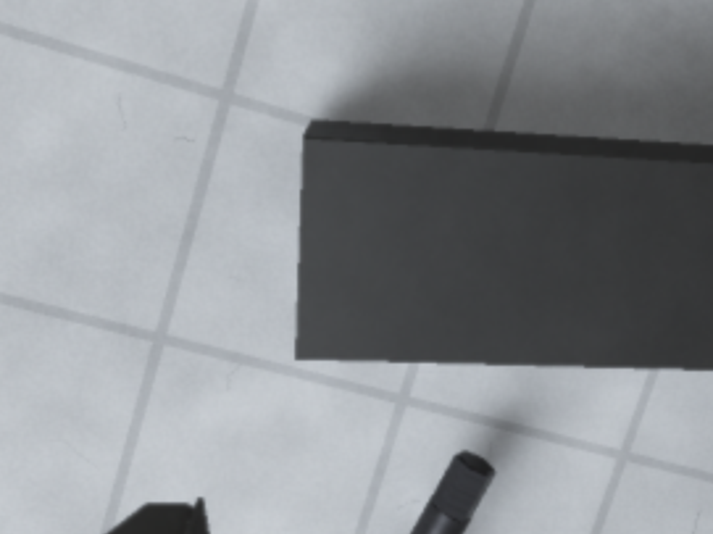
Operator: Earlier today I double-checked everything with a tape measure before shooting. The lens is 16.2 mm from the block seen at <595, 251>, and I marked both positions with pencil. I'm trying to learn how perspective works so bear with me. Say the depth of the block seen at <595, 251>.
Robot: That 16.2 mm doesn't fit this picture. I'd estimate 16.2cm.
